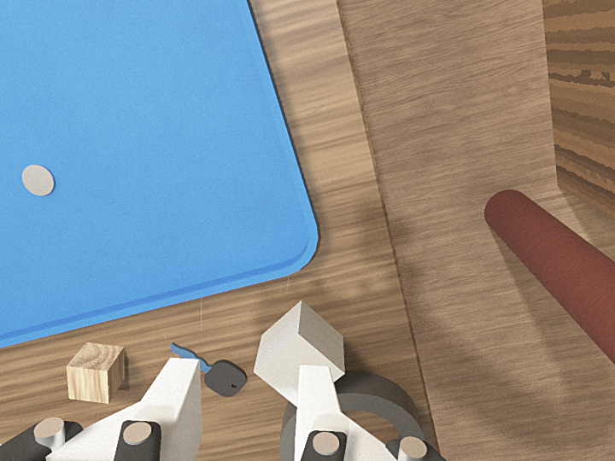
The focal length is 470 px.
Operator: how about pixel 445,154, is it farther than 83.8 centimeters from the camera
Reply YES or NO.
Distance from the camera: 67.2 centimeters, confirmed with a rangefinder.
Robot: NO.
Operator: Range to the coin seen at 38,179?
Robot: Around 21.8 centimeters.
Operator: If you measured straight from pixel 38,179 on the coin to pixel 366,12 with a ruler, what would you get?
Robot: Around 51.2 centimeters.
